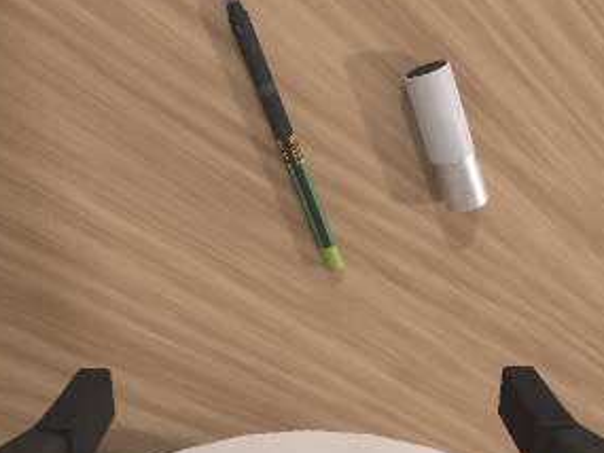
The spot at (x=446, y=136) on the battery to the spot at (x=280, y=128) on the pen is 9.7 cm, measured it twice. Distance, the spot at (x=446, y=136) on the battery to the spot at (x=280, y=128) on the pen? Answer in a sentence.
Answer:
I get 9.7 cm.
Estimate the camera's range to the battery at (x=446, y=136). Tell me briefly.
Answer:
31.1 cm from the camera.
